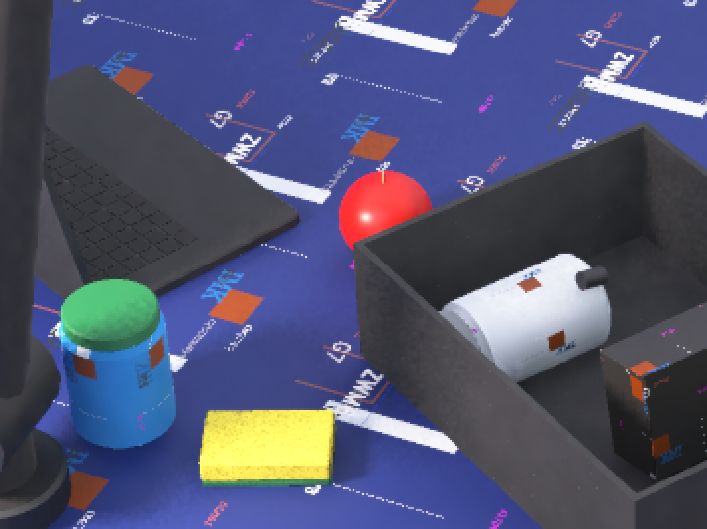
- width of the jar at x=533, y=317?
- About 0.08 meters.
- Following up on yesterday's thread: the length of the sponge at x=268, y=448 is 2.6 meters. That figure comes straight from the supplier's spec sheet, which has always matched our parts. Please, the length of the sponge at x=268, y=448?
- 2.6 meters can't be right. It looks like about 0.11 meters.
